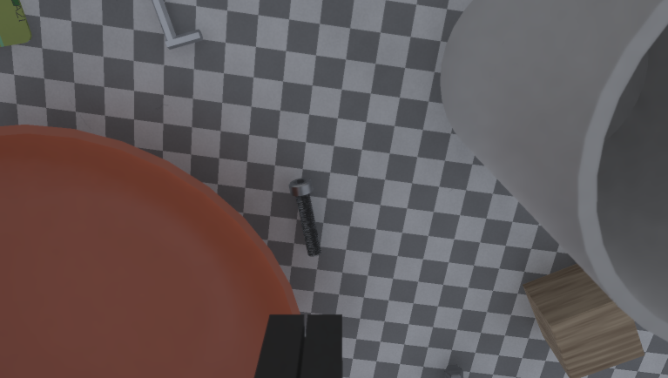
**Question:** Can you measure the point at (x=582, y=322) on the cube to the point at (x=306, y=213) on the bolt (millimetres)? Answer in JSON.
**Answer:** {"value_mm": 115}

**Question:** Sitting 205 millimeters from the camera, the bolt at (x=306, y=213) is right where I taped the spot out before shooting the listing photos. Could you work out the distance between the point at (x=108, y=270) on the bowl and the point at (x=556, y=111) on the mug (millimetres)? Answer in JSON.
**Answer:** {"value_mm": 201}

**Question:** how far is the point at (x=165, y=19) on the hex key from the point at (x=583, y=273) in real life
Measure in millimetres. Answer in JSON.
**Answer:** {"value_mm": 205}

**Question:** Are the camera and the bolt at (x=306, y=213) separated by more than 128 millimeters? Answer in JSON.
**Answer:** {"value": true}

